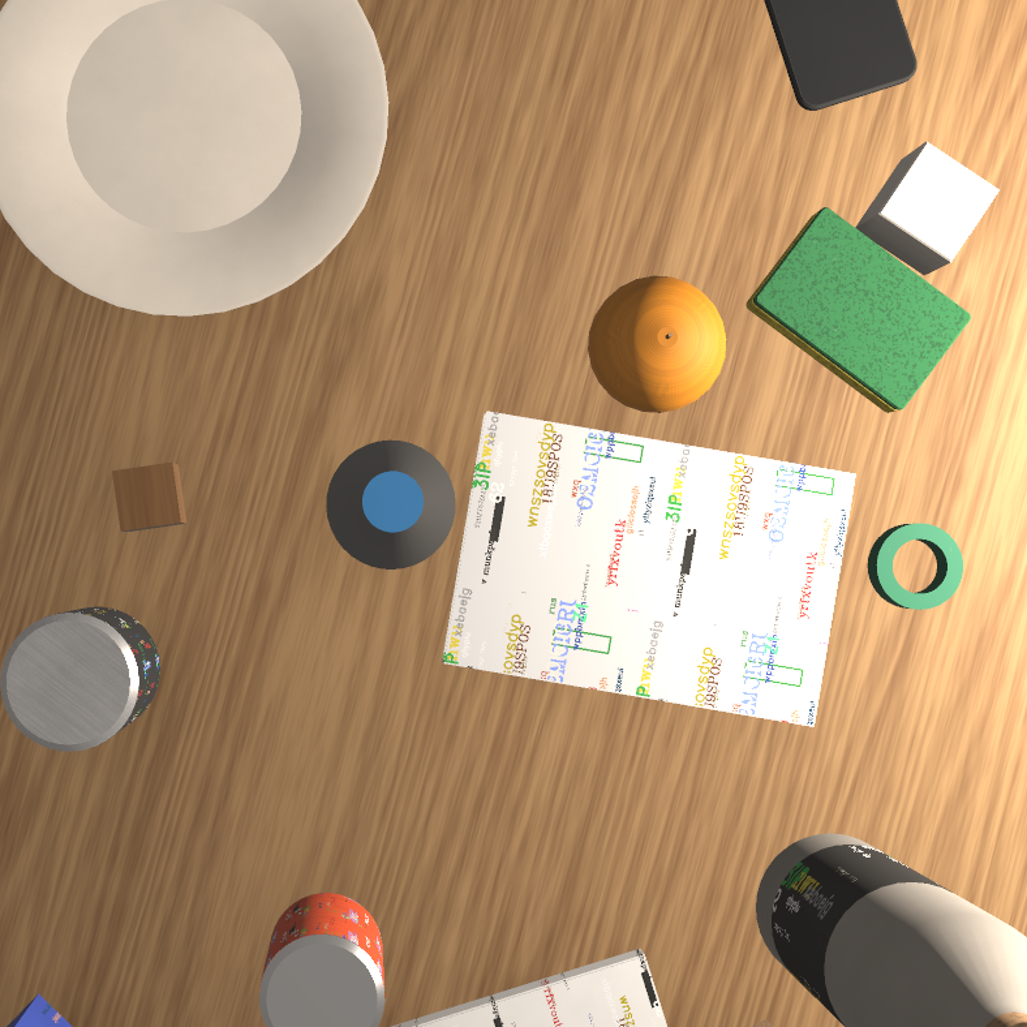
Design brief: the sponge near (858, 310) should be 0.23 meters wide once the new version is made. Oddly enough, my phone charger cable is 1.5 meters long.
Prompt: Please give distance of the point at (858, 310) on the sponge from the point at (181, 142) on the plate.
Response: 0.409 meters

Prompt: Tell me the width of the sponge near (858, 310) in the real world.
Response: 0.074 meters

